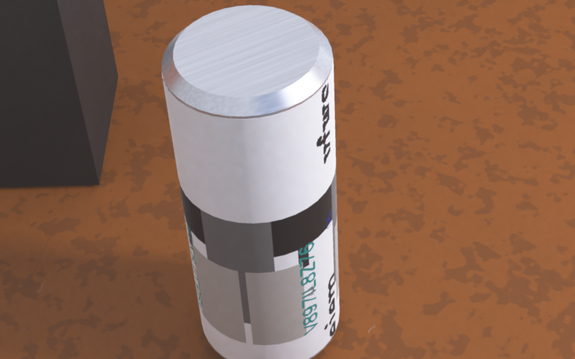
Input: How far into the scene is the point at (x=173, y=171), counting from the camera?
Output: The depth is 50.9 centimetres.
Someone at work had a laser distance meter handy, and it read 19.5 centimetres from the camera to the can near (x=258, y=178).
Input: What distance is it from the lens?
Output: I'll go with the given 19.5 centimetres.
